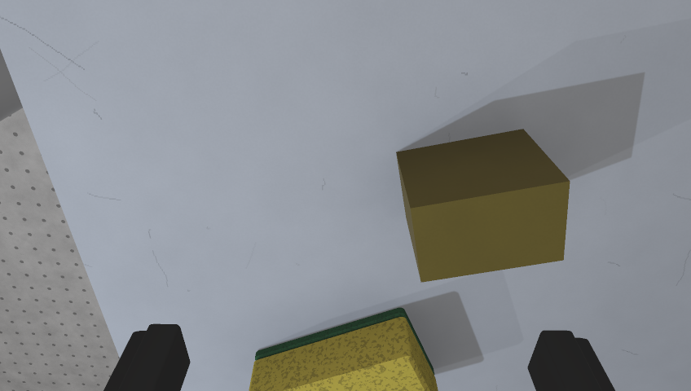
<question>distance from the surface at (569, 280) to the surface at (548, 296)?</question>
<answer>Around 15 millimetres</answer>
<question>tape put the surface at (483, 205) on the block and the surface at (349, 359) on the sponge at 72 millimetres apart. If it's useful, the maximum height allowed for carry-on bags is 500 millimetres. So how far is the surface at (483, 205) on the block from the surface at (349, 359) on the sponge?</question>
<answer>72 millimetres</answer>
